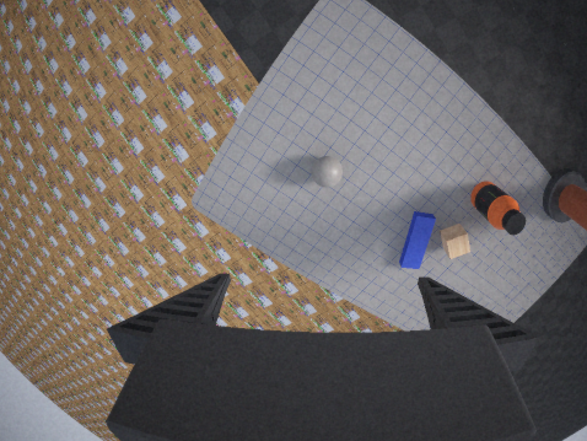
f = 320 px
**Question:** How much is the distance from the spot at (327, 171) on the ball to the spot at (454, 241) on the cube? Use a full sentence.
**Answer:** Measured in 3D, the distance from the spot at (327, 171) on the ball to the spot at (454, 241) on the cube is 20.8 cm.

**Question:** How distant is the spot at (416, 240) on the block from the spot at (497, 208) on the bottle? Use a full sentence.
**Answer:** Going straight from the spot at (497, 208) on the bottle to the spot at (416, 240) on the block covers 12.7 cm.

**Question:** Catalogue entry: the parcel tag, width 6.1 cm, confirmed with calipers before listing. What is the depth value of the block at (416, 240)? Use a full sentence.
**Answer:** The distance between the lens and the block at (416, 240) is 43.1 cm.

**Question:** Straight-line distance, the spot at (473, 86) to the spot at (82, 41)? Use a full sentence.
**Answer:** The distance from the spot at (473, 86) to the spot at (82, 41) is 147.5 cm.

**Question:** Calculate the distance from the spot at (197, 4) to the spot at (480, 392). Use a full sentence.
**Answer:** As the crow flies, the spot at (197, 4) to the spot at (480, 392) is 128.5 cm.

